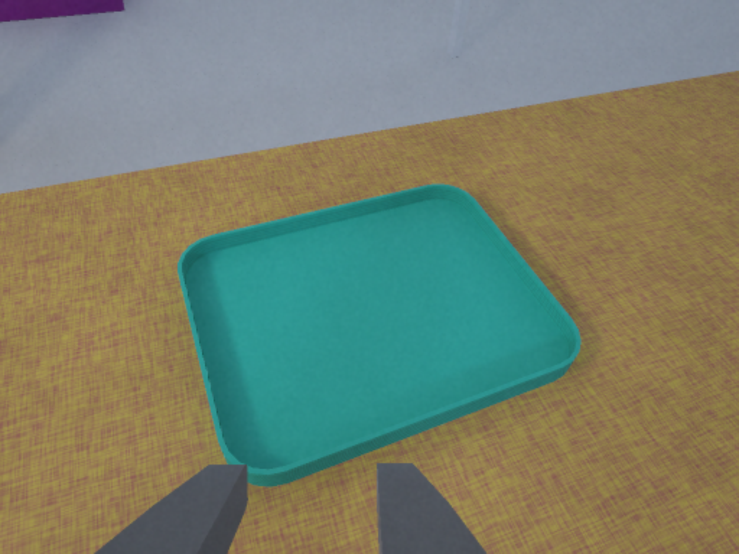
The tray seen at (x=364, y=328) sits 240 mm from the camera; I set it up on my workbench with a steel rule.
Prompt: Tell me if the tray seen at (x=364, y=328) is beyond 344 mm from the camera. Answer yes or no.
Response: no

